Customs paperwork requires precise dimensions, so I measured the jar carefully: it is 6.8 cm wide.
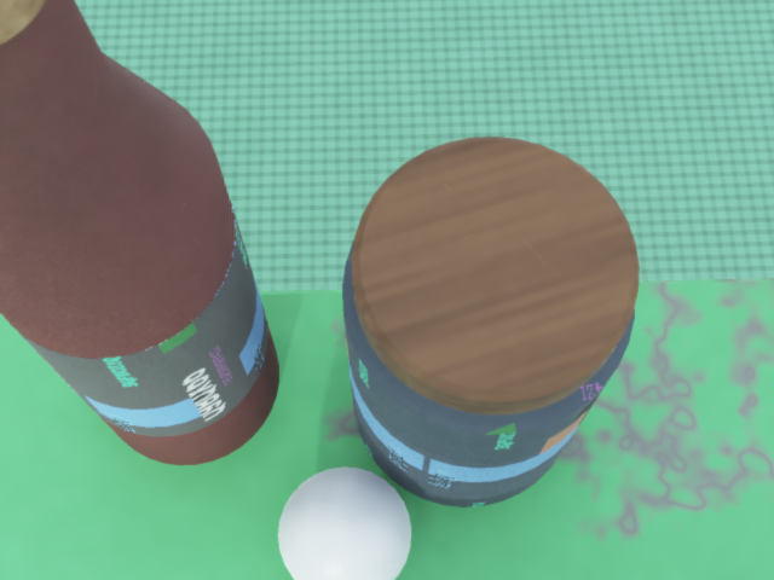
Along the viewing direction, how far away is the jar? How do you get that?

Physical size ≈ 6.8 cm (from the question)
Opposite edges: (345, 322), (633, 322)
Apparent size = 633 - 345 = 288 px
Focal length ≈ 1100 px
Distance = focal length · physical size / apparent size = 1100 · 6.8 / 288 = 26.0 cm
